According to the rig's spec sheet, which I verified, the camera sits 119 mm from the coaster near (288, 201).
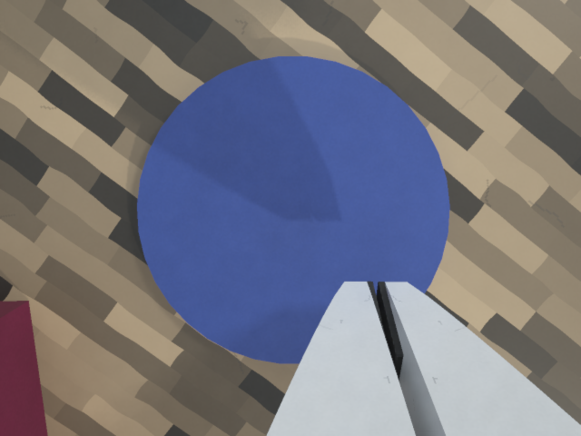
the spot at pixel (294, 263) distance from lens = 122 mm.
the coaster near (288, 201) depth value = 119 mm.
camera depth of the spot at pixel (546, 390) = 131 mm.
